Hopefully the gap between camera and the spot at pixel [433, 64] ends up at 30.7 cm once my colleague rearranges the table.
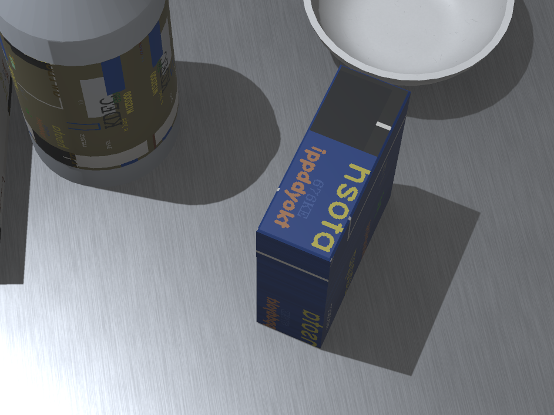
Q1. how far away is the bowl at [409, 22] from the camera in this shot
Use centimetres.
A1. Approx. 58.2 centimeters

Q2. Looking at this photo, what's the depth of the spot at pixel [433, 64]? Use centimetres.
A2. Approx. 57.1 centimeters

